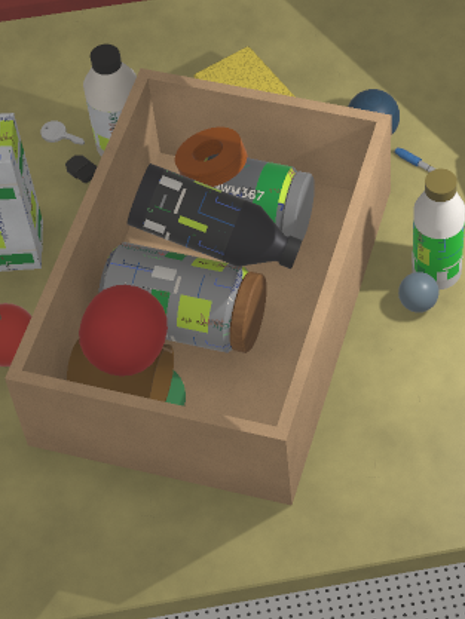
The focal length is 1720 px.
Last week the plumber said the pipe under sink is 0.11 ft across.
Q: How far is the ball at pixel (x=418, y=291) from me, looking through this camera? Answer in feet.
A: 5.5 ft
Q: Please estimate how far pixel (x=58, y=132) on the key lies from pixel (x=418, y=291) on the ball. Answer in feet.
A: 1.5 ft
